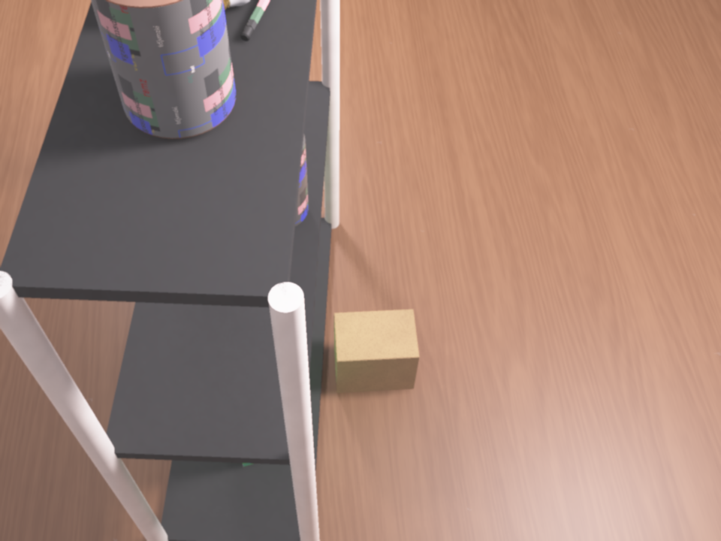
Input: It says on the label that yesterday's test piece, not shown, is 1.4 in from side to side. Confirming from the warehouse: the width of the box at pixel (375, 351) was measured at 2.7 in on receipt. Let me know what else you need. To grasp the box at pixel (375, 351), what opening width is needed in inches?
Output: 2.7 in
